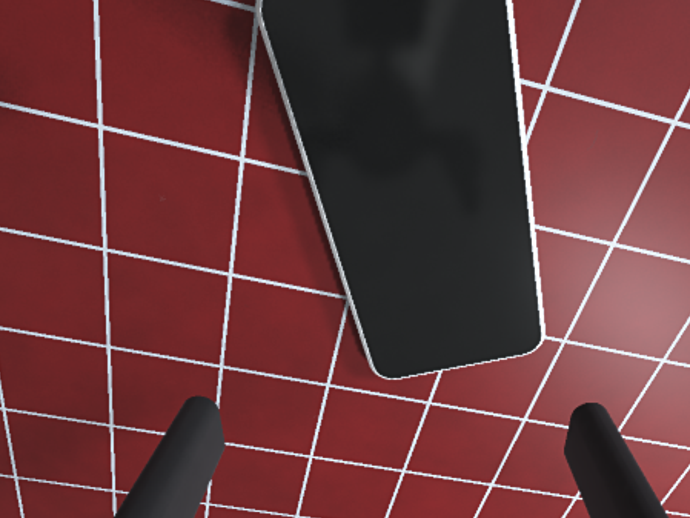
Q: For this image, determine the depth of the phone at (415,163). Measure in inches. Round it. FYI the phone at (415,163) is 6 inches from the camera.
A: 6 inches.
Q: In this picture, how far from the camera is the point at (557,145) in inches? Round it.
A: About 6 inches.
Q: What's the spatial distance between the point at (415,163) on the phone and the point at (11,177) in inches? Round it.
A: About 6 inches.
